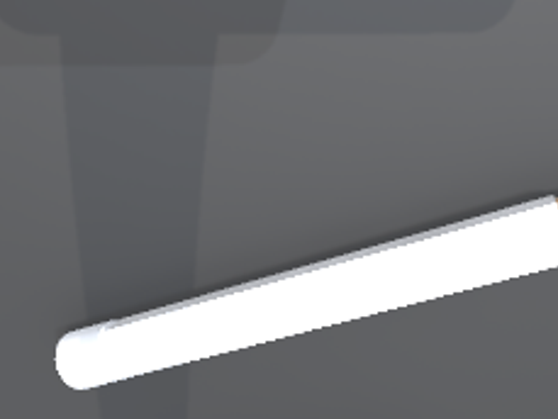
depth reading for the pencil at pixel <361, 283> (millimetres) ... 82
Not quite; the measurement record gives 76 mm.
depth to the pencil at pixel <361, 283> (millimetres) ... 76
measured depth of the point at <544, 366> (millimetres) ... 97
